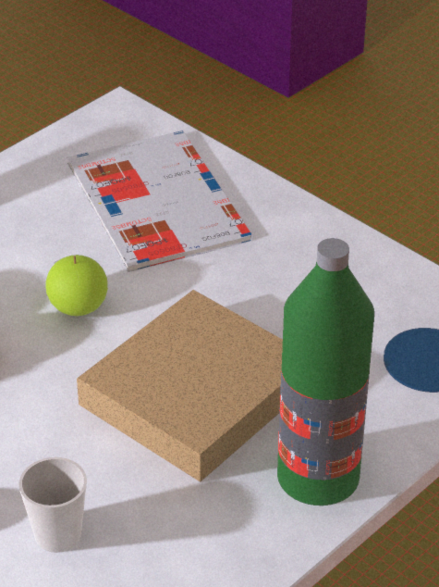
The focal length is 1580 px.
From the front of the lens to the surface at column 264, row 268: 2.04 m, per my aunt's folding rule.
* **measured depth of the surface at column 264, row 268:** 2.04 m.
